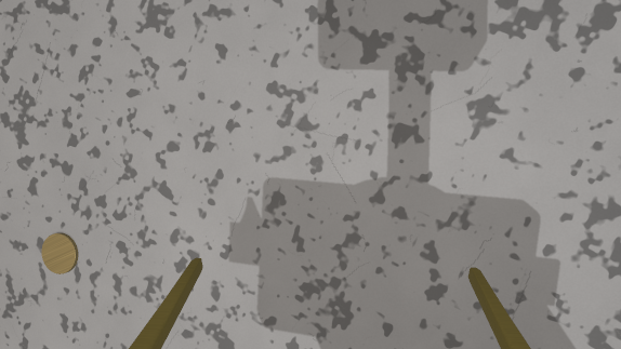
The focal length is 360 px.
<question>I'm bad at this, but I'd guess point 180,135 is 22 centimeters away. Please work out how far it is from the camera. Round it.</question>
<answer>17 centimeters</answer>
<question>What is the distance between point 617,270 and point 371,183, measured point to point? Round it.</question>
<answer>10 centimeters</answer>
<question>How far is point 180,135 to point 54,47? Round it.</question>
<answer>9 centimeters</answer>
